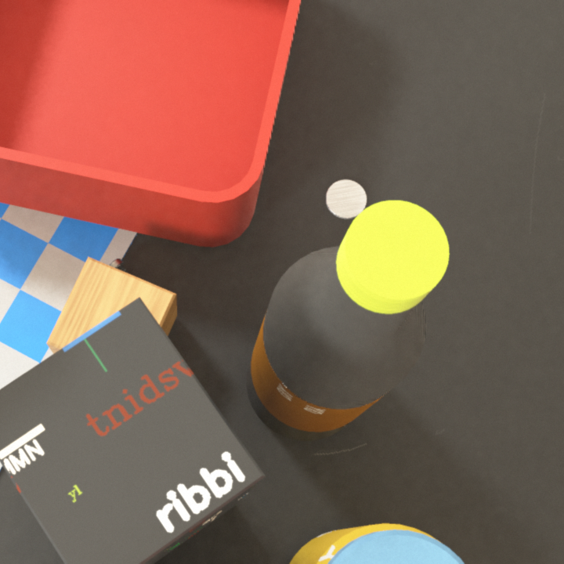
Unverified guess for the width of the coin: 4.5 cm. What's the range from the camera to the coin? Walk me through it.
Real size ≈ 2.1 cm
Endpoints: (326, 199), (366, 199)
Apparent size = 366 - 326 = 40 px
Focal length ≈ 990 px
Distance = focal length * real size / apparent size = 990 * 2.1 / 40 = 52.0 cm
